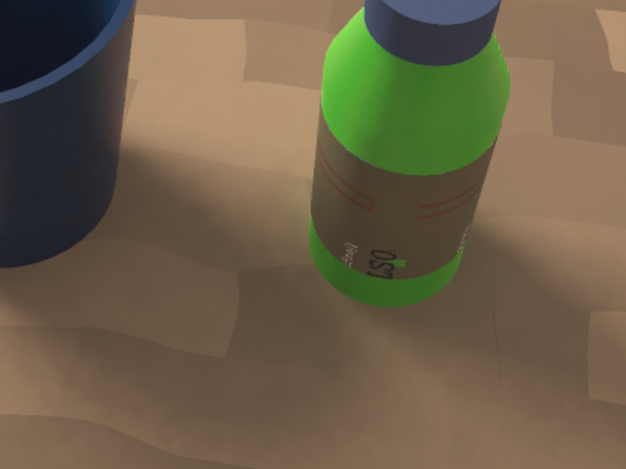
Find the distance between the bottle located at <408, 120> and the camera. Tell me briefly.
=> Maybe 24.9cm.
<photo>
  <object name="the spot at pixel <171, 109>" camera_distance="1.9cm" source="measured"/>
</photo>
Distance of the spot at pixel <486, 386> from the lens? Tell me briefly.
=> 30.1cm from the camera.
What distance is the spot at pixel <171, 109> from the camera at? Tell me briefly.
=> That 1.9cm doesn't fit this picture. I'd estimate 34.9cm.
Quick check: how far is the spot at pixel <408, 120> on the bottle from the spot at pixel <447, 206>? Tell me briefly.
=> About 3.5cm, straight-line.
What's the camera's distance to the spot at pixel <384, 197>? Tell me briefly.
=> Maybe 27.1cm.
